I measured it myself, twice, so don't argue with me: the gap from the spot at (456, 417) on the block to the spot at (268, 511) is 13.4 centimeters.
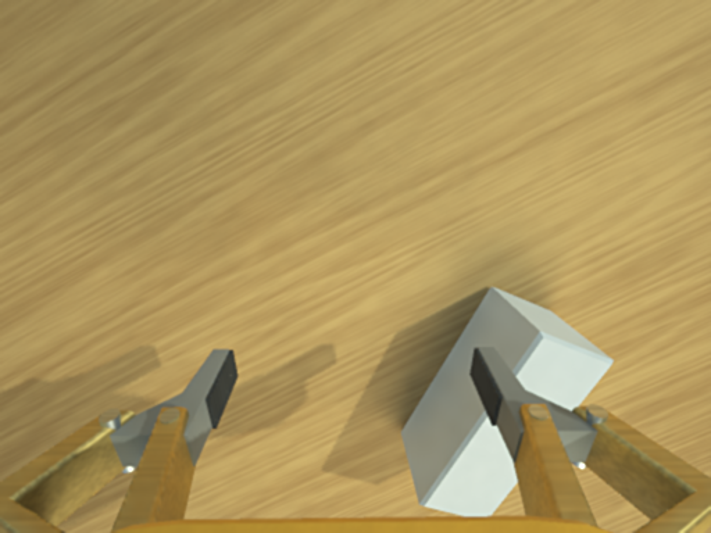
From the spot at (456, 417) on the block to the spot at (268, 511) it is 13.4 centimeters.
